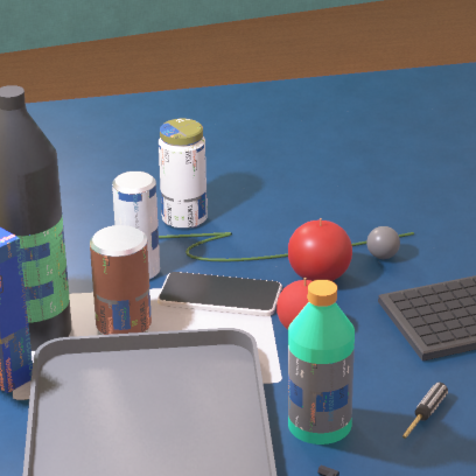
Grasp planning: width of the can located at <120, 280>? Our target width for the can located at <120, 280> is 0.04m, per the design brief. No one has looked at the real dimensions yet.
Maybe 0.06m.
